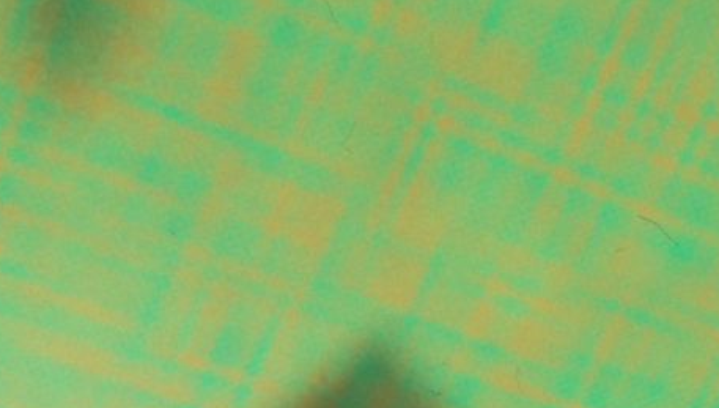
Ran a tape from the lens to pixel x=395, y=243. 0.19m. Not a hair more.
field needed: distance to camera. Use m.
0.19m.
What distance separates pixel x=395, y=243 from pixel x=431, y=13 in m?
0.04m
